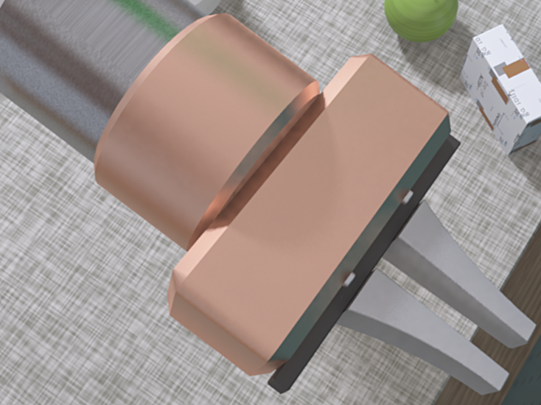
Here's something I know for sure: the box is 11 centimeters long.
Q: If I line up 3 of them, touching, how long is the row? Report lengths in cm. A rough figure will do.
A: Going by the figure you gave, it's 33 centimeters.
